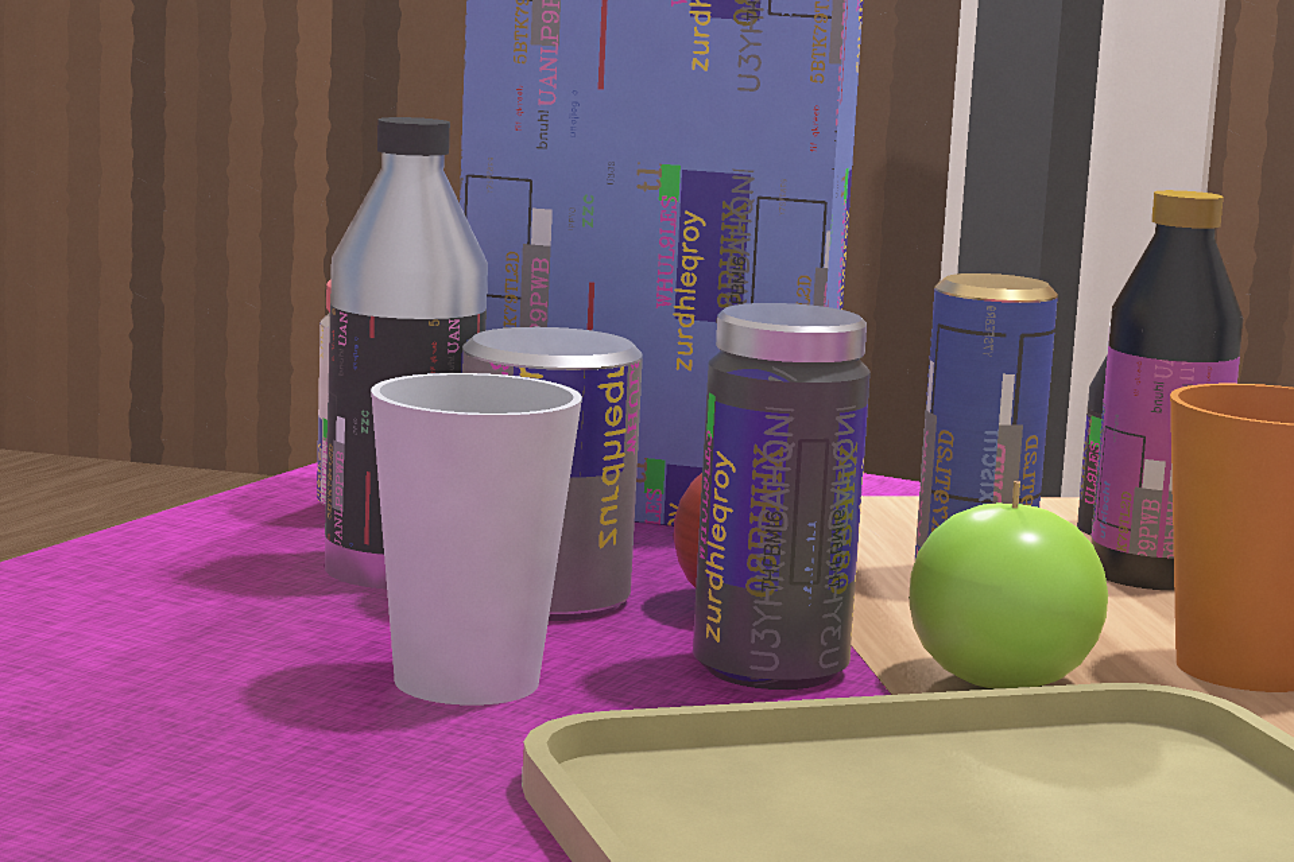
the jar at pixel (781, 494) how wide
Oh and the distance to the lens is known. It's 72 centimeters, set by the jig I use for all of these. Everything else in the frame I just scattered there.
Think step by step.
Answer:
Distance = 72.0 cm (your figure)
Endpoints: (701, 492), (860, 500)
Span in the image = sqrt((860 - 701)**2 + (500 - 492)**2) = 159 px
Focal length ~ 2460 px
True span = distance * span in the image / focal length = 72.0 * 159 / 2460 = 4.7 cm
